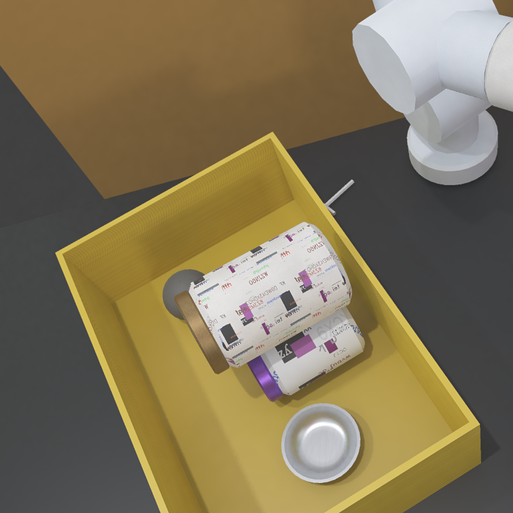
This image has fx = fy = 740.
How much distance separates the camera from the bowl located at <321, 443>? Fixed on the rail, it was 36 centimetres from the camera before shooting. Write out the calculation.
Distance ≈ 36.0 cm (given)
Answer: 36.0 cm
